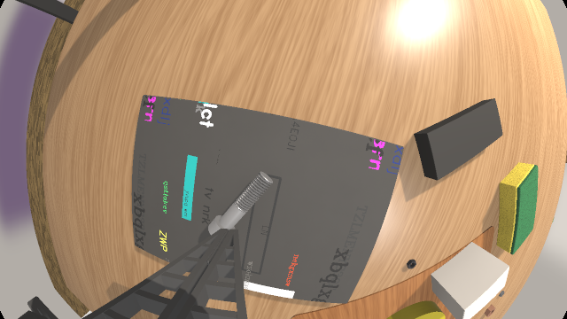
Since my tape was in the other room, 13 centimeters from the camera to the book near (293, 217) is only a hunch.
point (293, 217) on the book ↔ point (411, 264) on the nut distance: 15 centimeters
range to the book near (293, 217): 15 centimeters
